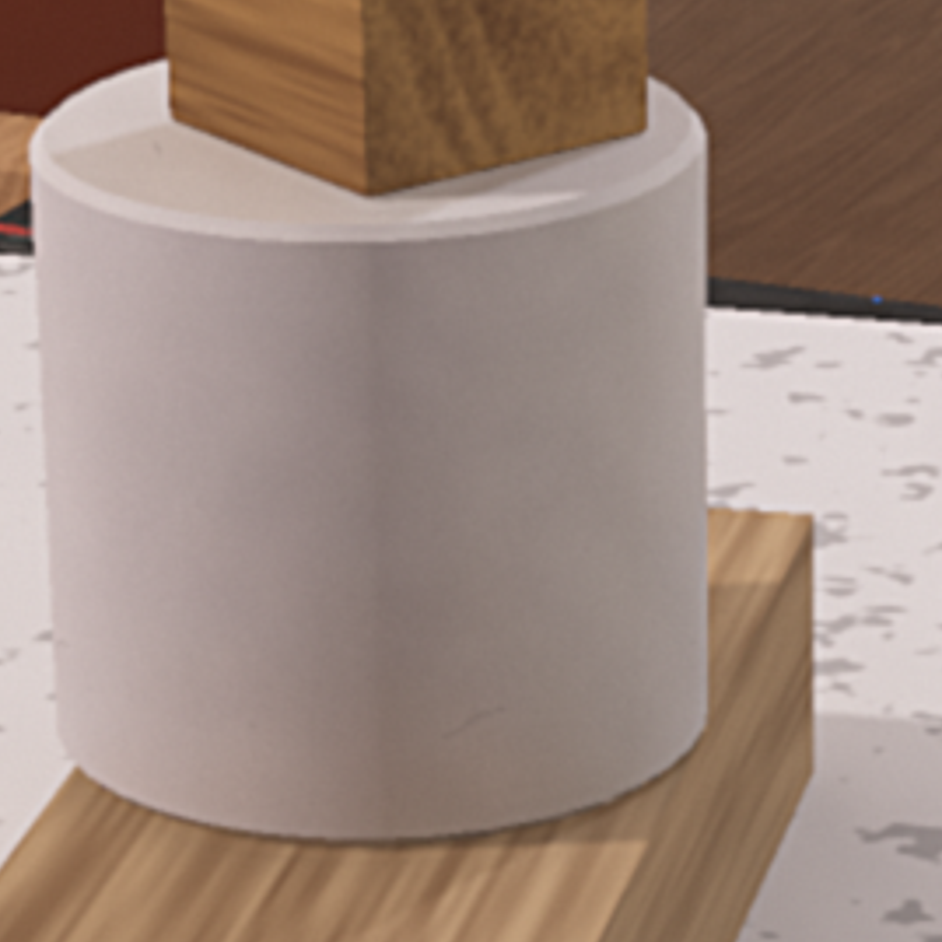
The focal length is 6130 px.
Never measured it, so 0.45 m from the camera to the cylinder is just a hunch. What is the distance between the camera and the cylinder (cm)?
approx. 55.3cm
